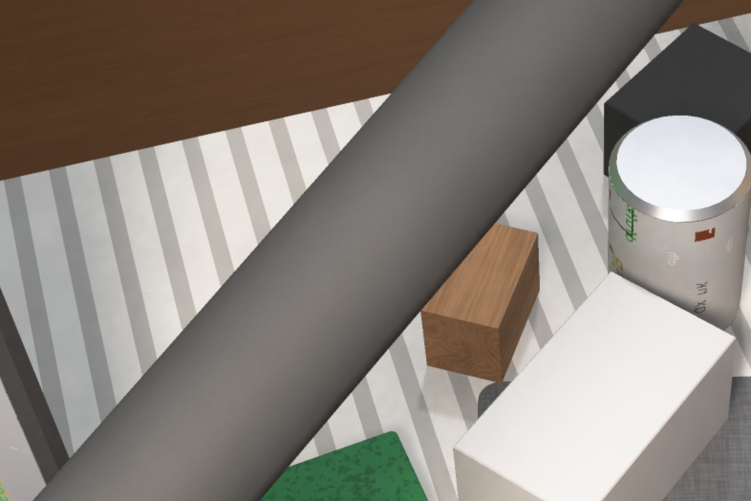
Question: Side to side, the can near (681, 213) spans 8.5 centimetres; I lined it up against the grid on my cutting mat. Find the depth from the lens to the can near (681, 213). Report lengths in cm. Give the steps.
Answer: Actual size ≈ 8.5 cm (as stated)
Edge pixels: (609, 213), (747, 227)
Size in pixels = √((747 − 609)² + (227 − 213)²) = 139 px
Focal length ≈ 1840 px
Distance from the camera = focal length × actual size / size in pixels = 1840 × 8.5 / 139 = 112.5 cm
